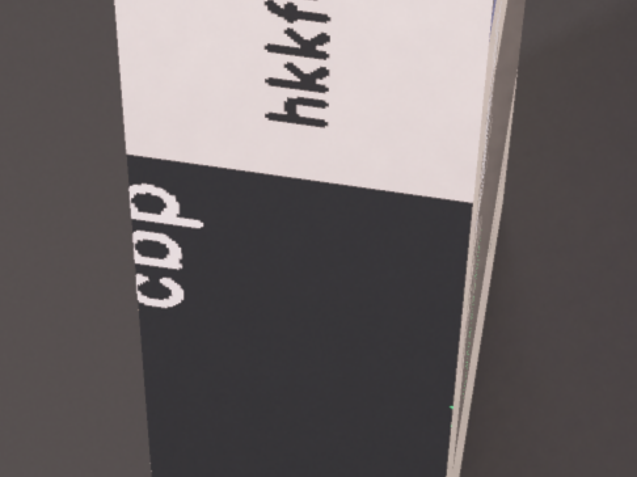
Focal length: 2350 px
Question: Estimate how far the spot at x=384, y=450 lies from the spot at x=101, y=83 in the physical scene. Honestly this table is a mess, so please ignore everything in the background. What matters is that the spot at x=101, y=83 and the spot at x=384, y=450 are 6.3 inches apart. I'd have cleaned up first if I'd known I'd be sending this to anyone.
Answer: 6.3 inches

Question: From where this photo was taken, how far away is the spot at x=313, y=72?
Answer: about 11.1 inches

